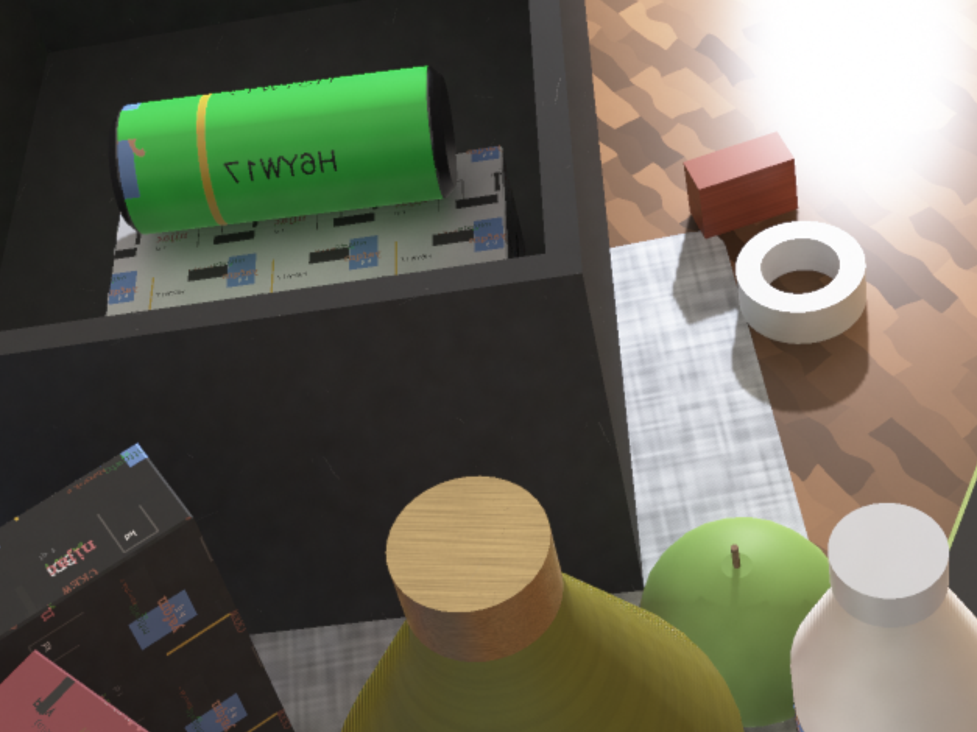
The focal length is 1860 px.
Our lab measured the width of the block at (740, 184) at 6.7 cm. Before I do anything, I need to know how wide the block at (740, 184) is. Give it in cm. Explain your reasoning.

True size ≈ 6.7 cm (from the question)
There's nothing to calculate: the width is 6.7 cm.
